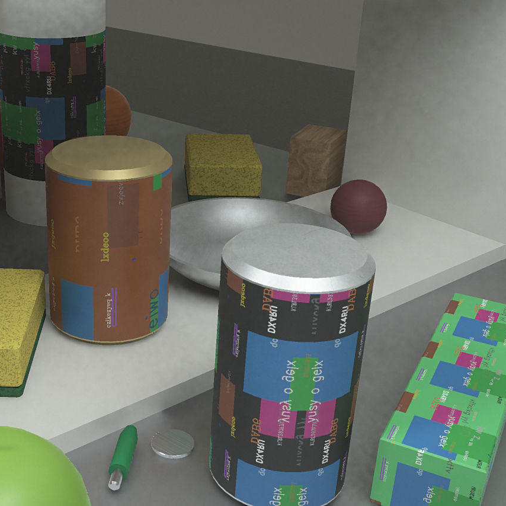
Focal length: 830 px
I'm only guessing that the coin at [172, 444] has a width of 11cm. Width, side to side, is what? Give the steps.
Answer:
Distance ≈ 42.8 cm
Endpoints: (151, 443), (194, 443)
Apparent size = 194 - 151 = 43 px
Actual size = distance · apparent size / focal length = 42.8 · 43 / 830 = 2.2 cm
